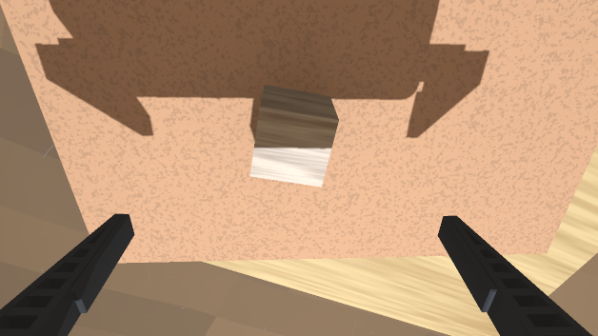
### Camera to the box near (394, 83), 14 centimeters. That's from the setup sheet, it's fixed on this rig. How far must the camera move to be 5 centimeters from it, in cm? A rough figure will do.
9 centimeters

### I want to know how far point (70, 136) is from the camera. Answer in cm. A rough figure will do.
15 centimeters

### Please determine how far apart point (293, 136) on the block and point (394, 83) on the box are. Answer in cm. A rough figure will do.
5 centimeters

